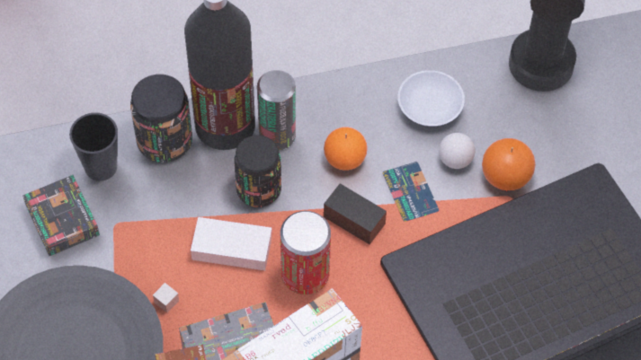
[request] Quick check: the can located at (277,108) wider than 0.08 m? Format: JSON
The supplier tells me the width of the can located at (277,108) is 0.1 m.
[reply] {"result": true}
